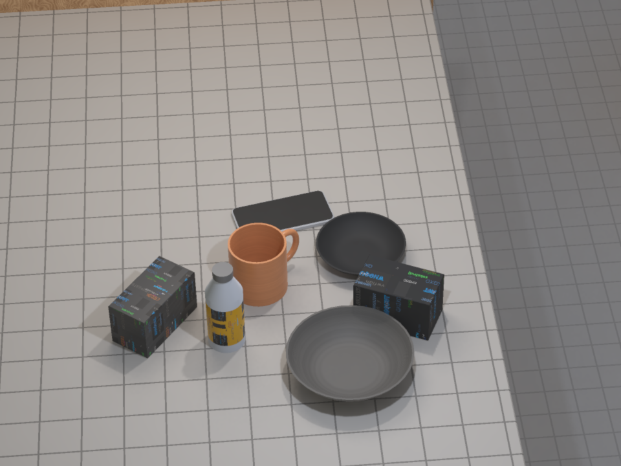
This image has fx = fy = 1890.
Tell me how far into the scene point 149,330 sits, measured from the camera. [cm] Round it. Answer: Roughly 274 centimetres.
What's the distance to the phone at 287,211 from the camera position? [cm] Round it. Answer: It's about 298 centimetres away.
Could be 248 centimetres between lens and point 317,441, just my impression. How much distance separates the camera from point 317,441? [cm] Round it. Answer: Its depth is about 265 centimetres.
